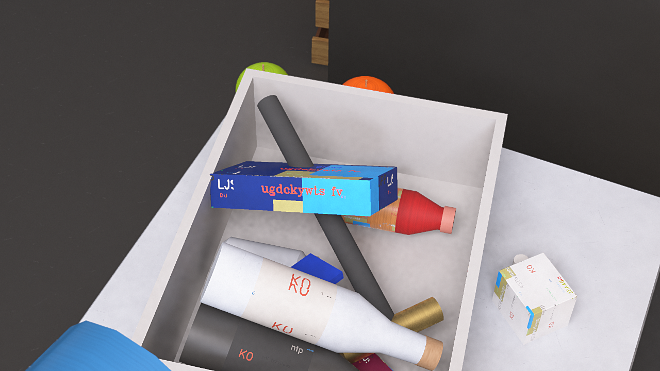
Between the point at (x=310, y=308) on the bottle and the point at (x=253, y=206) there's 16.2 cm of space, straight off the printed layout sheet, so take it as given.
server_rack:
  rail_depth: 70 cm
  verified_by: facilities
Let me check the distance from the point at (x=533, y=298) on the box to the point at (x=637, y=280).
15.8 cm

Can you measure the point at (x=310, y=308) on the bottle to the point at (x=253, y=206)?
16.2 cm

